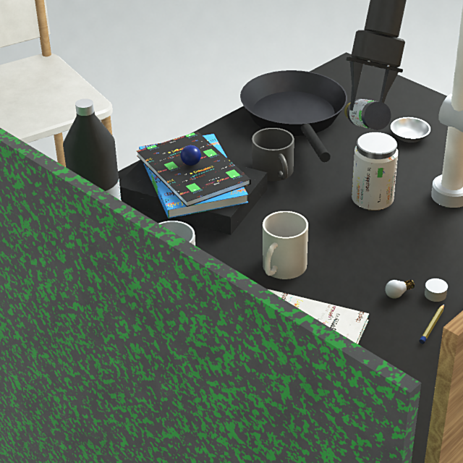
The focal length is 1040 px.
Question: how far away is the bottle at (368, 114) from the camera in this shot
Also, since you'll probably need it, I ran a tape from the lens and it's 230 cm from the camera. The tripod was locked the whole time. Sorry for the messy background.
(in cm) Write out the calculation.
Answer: Depth = 230.0 cm (your figure)
So the depth is 230.0 cm.
